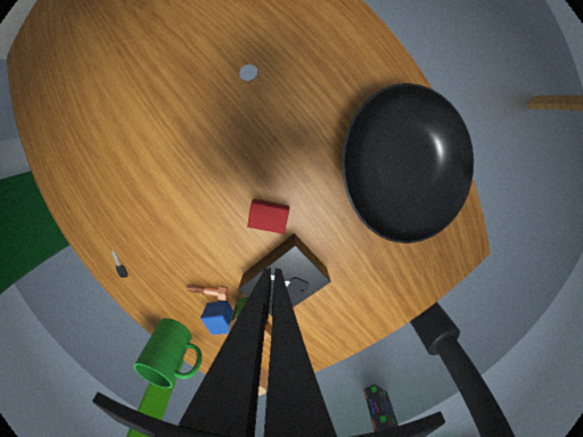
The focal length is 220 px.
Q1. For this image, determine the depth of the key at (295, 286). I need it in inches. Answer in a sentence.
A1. It's 10 in away.

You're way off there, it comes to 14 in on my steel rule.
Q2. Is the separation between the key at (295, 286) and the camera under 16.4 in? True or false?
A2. True.

